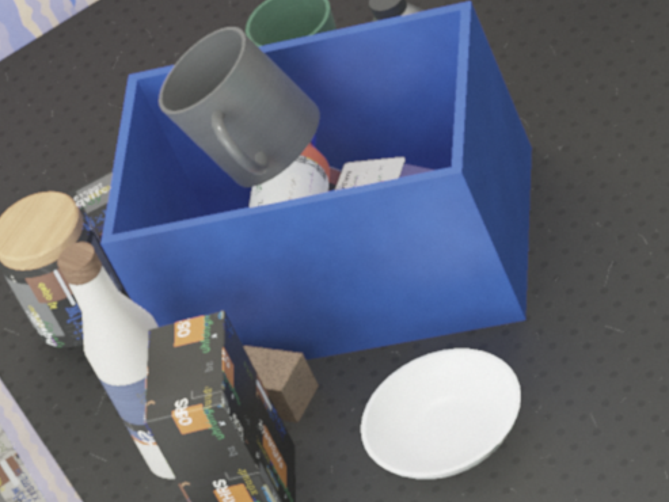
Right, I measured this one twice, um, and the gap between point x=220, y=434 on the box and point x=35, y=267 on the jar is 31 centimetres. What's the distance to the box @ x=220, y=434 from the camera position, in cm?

234

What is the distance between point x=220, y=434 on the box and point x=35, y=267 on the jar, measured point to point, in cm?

31

